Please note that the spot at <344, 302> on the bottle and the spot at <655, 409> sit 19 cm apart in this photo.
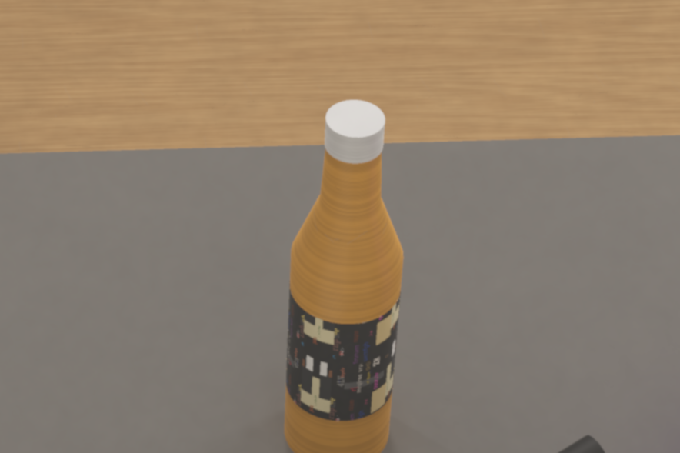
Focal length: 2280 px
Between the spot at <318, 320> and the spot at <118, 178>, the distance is 24 cm.
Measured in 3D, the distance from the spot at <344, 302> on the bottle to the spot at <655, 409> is 19 cm.
